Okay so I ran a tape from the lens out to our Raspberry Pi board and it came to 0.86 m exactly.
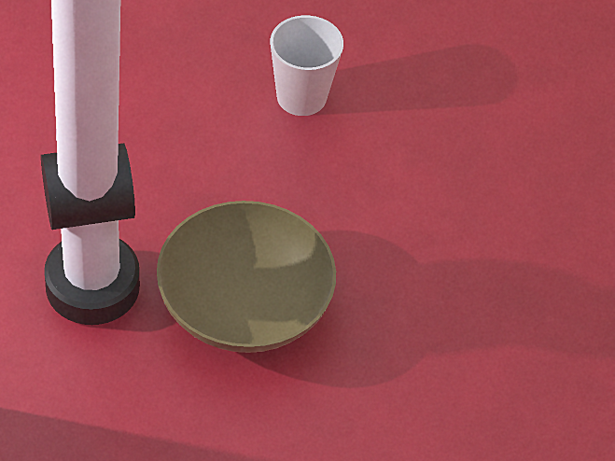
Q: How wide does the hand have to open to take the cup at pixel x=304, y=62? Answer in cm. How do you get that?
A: Depth ≈ 194.3 cm
Edge pixels: (272, 65), (337, 65)
Size in pixels = 337 - 272 = 65 px
Focal length ≈ 1910 px
Actual size = depth * size in pixels / focal length = 194.3 * 65 / 1910 = 6.6 cm
